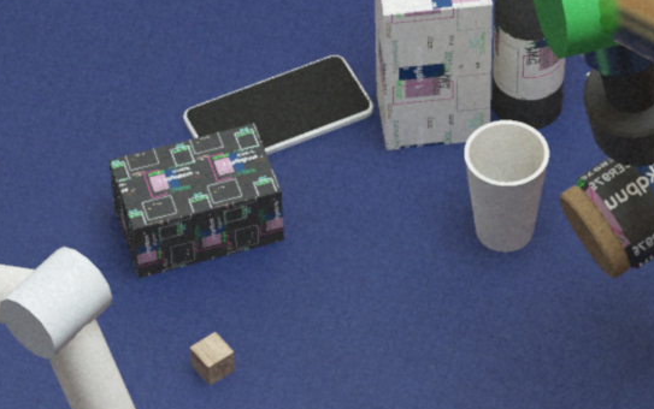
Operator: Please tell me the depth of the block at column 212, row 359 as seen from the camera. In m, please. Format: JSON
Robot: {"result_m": 2.66}
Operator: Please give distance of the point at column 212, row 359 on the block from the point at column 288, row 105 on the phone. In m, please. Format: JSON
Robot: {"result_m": 0.29}
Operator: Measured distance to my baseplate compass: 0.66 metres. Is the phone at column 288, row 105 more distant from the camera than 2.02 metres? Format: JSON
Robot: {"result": true}
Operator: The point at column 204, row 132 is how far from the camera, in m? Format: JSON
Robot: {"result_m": 2.83}
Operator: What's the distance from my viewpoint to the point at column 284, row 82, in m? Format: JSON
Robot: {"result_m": 2.86}
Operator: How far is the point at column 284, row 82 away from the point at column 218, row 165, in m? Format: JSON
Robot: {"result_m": 0.16}
